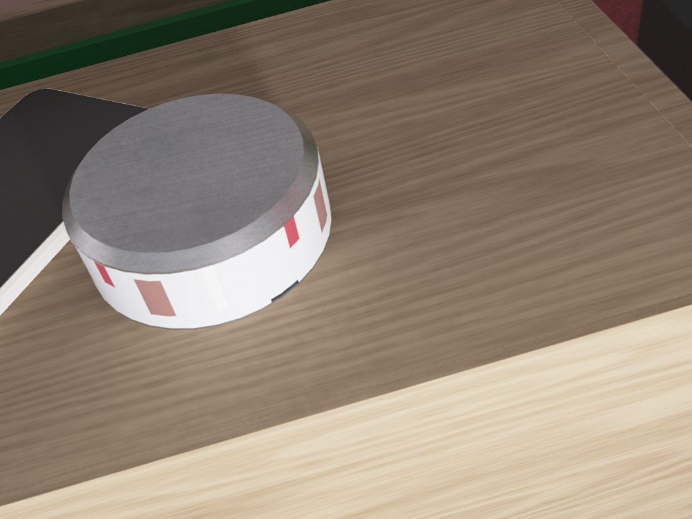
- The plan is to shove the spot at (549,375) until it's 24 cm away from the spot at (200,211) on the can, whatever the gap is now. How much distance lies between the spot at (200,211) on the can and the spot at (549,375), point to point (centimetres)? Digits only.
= 11.6
